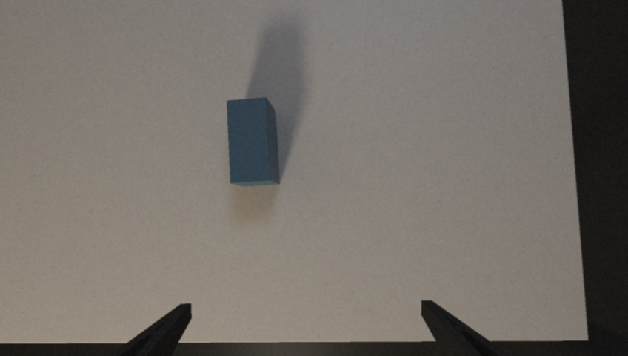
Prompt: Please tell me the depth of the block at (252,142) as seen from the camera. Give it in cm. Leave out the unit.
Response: 43.5

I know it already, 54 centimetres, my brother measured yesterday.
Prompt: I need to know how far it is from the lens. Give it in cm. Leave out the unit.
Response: 54

